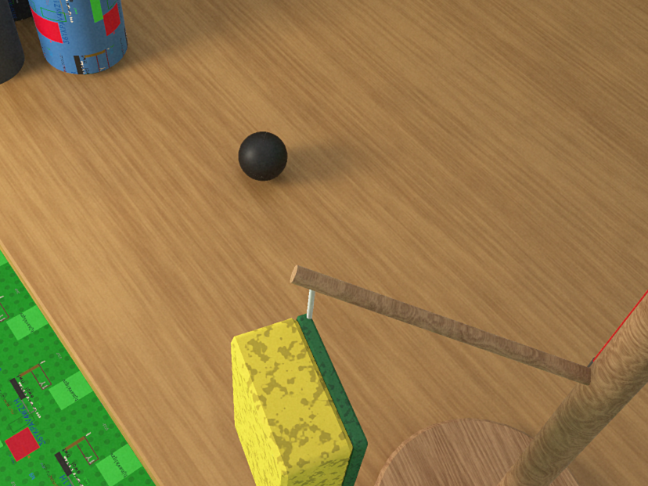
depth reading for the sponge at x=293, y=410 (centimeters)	30.6
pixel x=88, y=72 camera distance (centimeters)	74.3
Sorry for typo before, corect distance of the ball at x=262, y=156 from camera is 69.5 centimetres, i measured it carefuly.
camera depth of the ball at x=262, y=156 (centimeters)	69.5
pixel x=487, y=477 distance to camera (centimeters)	56.9
